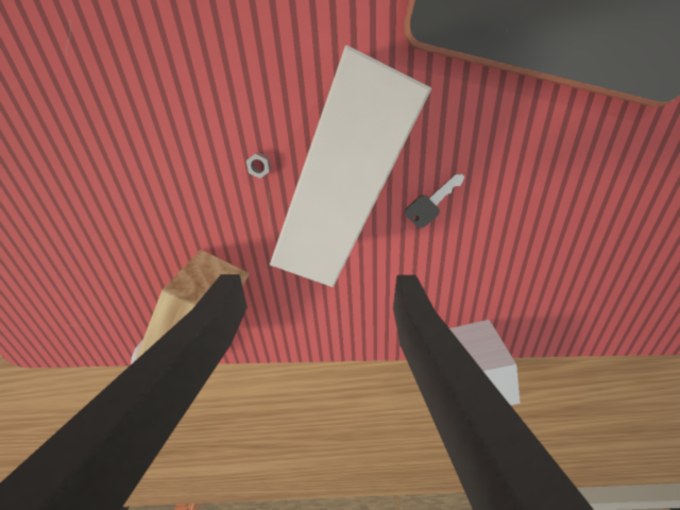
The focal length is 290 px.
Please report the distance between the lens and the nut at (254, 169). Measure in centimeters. roughly 18.3 centimetres
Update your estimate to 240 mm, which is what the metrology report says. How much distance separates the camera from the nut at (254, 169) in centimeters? 24 centimetres
